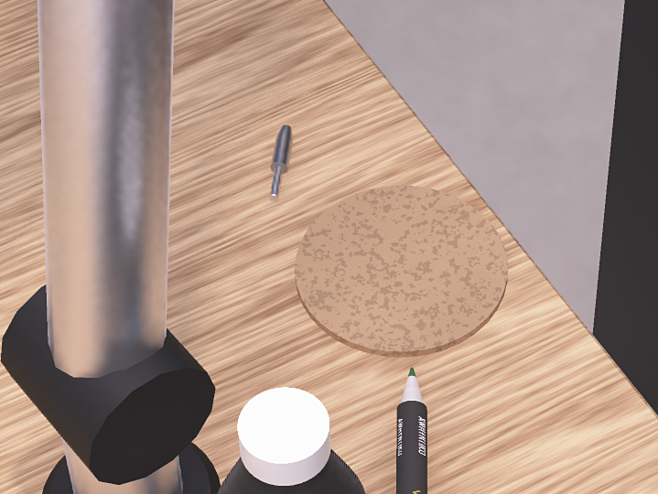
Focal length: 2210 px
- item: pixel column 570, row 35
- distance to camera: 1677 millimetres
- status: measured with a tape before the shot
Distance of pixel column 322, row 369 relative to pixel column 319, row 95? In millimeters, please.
126
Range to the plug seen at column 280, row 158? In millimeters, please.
793
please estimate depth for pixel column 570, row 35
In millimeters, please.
1677
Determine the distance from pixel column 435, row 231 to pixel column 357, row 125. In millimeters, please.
61
